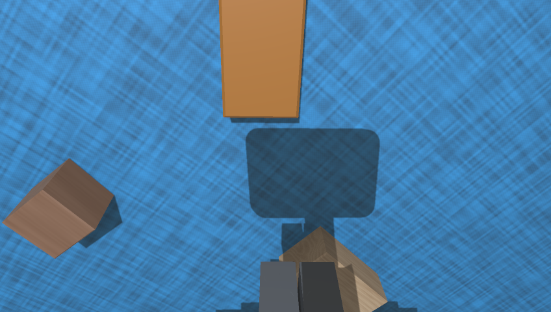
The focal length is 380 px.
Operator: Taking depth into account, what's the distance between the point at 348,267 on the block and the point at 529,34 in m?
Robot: 0.165 m.
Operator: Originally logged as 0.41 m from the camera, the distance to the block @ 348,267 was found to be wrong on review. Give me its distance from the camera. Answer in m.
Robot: 0.244 m.
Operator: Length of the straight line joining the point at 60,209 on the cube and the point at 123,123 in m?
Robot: 0.055 m.
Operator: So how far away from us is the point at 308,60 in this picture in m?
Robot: 0.2 m.
